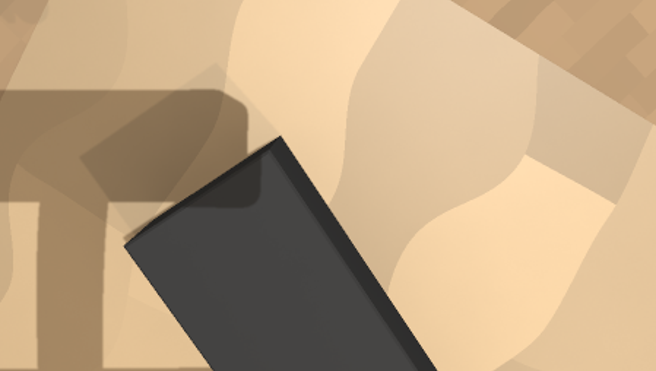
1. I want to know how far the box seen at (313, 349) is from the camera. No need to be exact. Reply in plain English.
The camera sees the box seen at (313, 349) at a depth of 24 centimeters.
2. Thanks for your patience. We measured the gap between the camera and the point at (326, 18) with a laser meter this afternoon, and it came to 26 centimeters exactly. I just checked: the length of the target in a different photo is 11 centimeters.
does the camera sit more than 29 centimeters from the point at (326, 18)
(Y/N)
N
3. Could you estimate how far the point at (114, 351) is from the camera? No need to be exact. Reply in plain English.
Relative to the camera, the point at (114, 351) sits at a depth of 28 centimeters.
